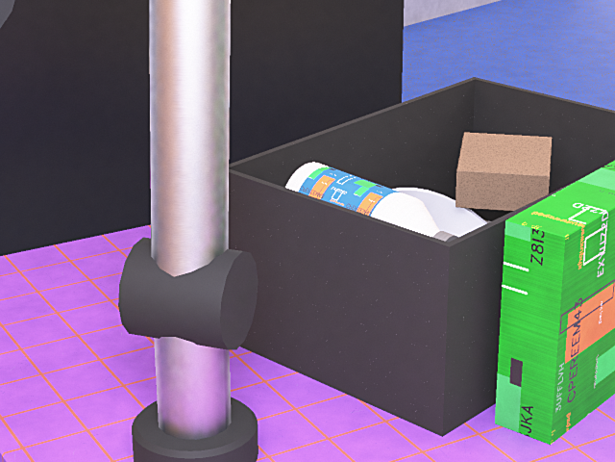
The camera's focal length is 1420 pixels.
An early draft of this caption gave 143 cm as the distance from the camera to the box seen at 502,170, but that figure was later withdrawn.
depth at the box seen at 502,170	132.3 cm
